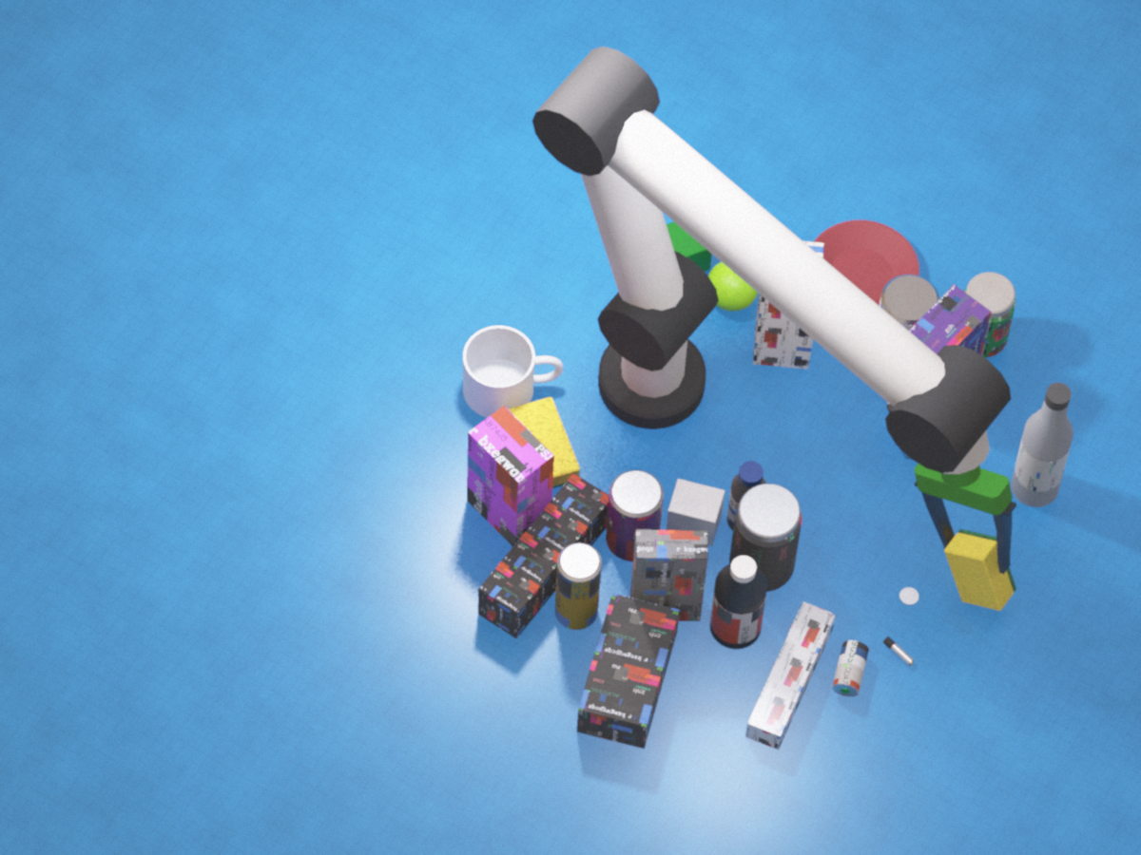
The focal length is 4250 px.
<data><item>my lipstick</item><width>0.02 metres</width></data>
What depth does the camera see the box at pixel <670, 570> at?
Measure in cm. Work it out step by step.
Actual size ~ 8.8 cm
Opposite edges: (633, 570), (705, 577)
Size in pixels = sqrt((705 - 633)**2 + (577 - 570)**2) = 72 px
Distance from the camera = focal length * actual size / size in pixels = 4250 * 8.8 / 72 = 519.4 cm
